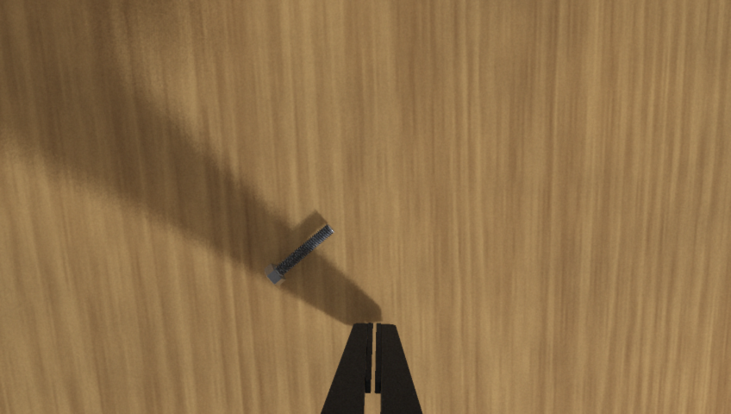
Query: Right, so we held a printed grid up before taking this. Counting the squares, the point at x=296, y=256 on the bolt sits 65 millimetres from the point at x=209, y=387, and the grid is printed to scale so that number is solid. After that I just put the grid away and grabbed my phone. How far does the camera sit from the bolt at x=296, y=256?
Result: 165 millimetres
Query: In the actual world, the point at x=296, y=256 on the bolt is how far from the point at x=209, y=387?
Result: 65 millimetres
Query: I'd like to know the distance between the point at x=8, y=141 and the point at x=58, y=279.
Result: 51 millimetres
